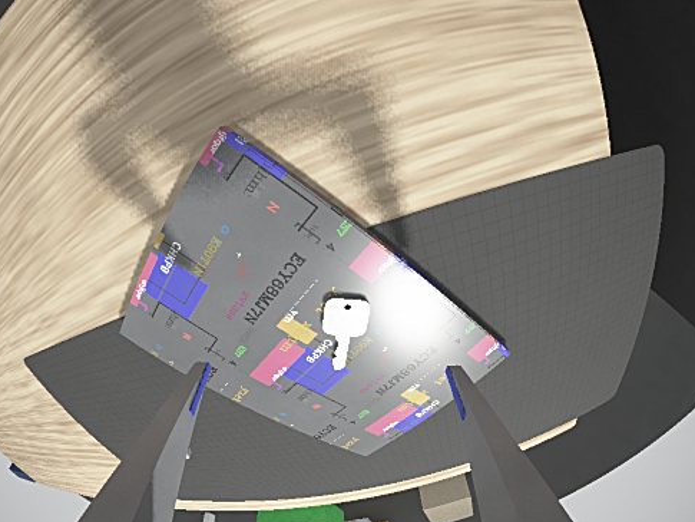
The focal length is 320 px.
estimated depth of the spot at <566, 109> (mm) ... 136
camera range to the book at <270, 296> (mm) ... 166
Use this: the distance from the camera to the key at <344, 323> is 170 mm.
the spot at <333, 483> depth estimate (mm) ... 284
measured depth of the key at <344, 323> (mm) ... 170
